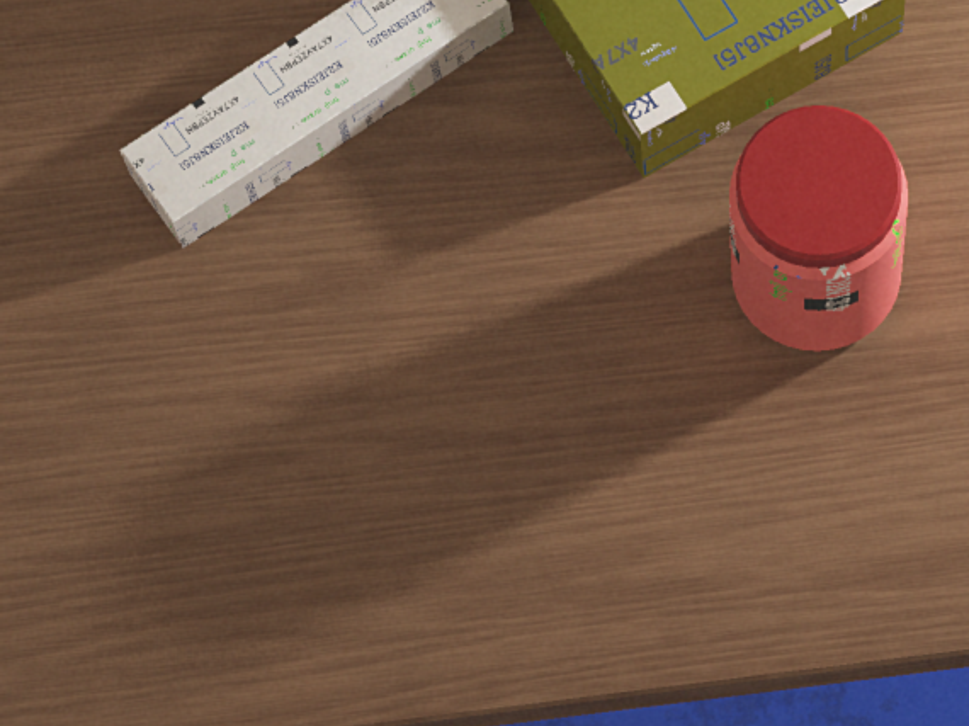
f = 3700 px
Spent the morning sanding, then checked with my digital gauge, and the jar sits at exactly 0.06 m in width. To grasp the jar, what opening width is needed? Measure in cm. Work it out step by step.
Actual span ≈ 6.0 cm, as given
There's nothing to calculate: the width is 6.0 cm.
